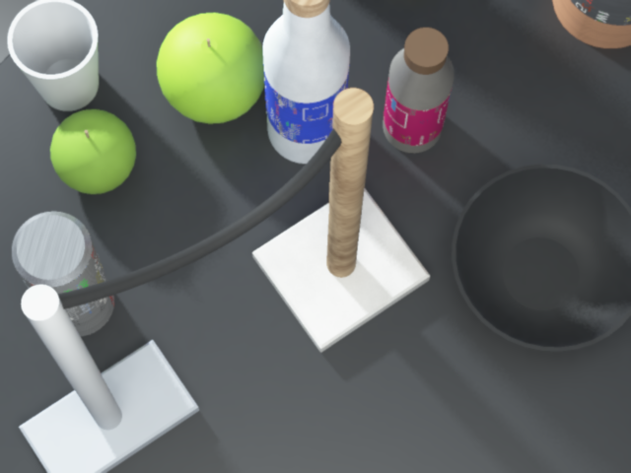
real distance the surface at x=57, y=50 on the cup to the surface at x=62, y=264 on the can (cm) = 24.4
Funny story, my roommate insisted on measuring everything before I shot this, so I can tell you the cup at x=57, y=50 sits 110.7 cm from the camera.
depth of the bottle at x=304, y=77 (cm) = 96.4
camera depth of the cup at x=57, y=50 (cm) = 110.7
